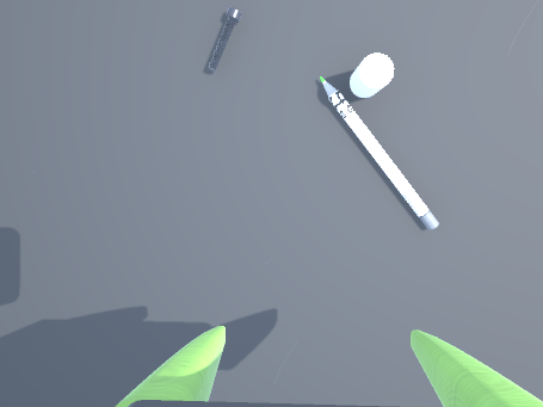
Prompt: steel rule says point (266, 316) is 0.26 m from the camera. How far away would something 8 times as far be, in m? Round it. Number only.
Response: 2.08

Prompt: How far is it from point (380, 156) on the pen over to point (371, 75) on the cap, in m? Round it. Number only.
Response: 0.05

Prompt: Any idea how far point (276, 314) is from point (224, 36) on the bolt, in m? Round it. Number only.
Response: 0.19

